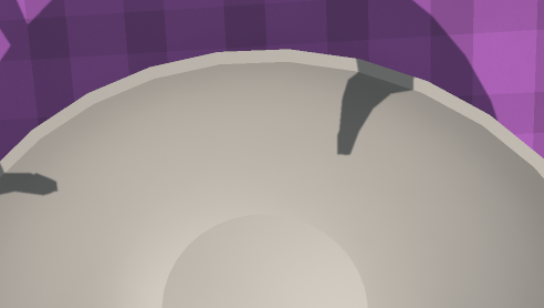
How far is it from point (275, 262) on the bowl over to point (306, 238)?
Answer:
About 15 mm
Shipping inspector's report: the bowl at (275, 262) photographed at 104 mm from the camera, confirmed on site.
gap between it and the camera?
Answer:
104 mm
